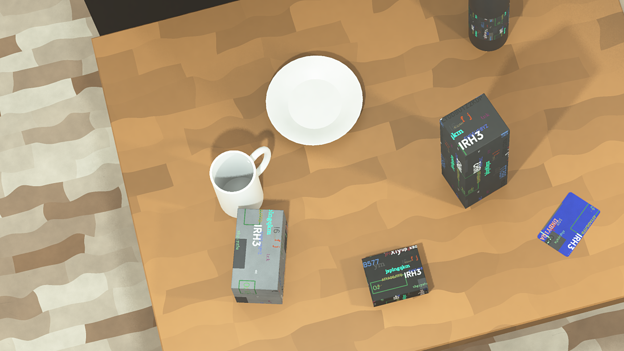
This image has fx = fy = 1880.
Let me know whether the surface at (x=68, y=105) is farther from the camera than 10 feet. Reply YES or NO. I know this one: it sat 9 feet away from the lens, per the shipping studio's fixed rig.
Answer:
NO.
